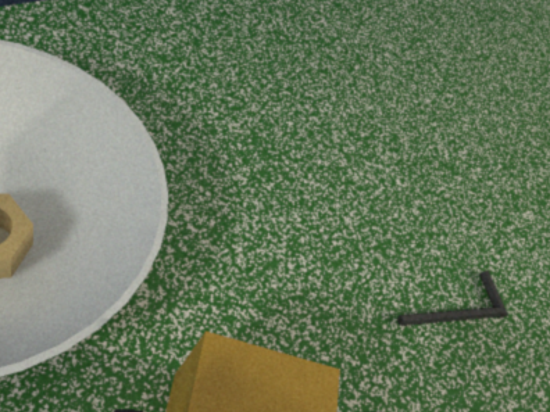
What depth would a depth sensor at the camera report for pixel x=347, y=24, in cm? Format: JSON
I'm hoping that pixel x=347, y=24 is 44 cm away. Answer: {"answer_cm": 42.7}
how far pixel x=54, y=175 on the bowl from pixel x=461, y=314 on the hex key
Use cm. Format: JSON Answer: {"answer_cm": 22.8}
